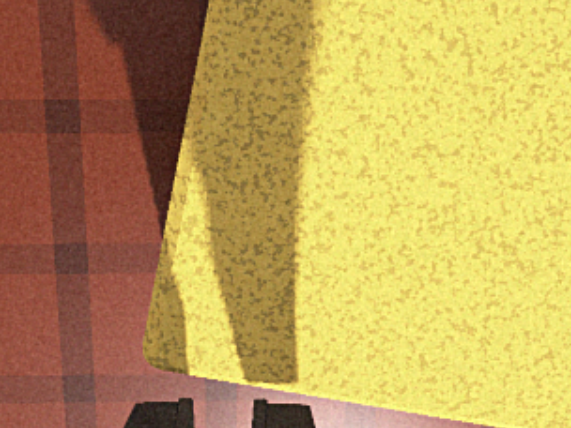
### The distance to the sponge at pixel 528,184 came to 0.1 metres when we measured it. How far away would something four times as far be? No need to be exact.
0.4 metres

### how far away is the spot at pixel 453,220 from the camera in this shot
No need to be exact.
0.1 metres

